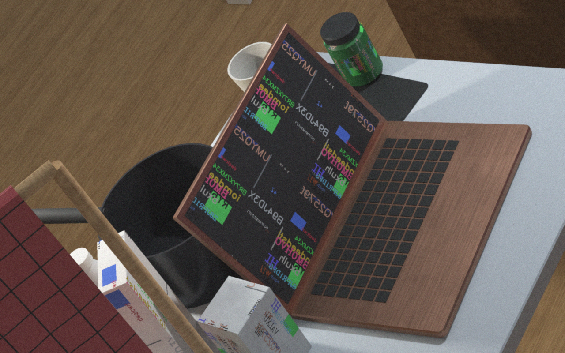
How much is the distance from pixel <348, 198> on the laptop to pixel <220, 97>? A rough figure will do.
6 feet
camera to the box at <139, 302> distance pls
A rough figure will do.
5 feet
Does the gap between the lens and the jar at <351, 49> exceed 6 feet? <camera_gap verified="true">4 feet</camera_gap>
No
